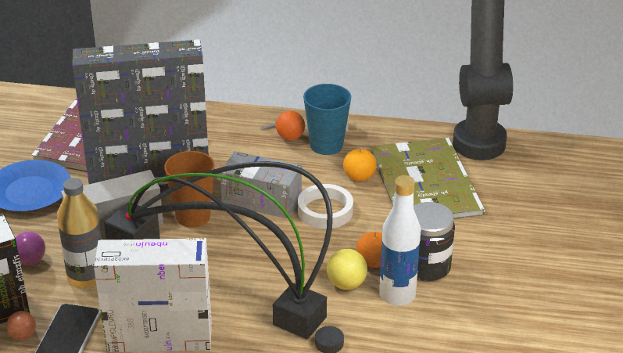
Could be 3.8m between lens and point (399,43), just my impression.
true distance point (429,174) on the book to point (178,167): 0.46m
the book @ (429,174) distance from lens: 2.18m
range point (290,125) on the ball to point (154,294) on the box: 0.59m
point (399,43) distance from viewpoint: 4.25m
